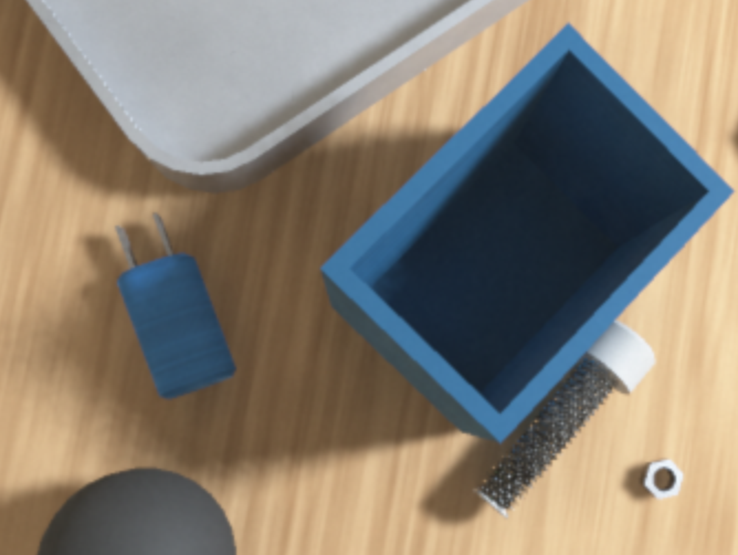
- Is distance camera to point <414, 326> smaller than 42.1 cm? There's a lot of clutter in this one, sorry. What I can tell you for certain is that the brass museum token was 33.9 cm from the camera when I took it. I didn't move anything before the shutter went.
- Yes
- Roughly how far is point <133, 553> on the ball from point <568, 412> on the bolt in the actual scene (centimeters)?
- 14.3 cm
